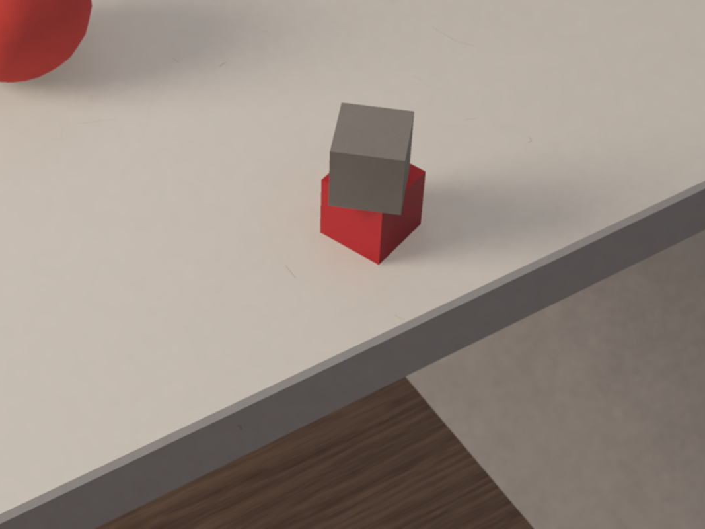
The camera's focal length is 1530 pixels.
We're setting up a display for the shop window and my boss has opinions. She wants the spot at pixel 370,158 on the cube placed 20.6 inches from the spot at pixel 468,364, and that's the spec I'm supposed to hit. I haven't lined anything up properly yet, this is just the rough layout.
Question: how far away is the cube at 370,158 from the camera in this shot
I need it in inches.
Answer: 20.2 inches

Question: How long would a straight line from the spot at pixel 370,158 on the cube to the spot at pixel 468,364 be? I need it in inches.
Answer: 36.2 inches

